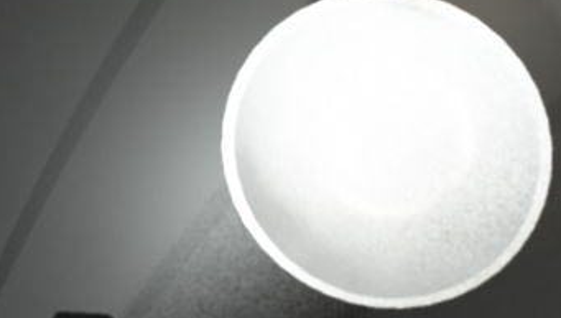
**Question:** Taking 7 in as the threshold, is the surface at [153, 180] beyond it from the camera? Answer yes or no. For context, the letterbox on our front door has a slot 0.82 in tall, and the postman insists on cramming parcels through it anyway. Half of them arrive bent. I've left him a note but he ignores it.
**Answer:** yes

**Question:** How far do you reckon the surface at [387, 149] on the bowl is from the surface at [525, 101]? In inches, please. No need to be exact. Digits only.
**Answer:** 2

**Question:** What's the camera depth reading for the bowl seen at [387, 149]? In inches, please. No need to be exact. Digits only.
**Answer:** 7

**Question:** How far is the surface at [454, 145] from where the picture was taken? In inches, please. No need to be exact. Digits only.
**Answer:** 7

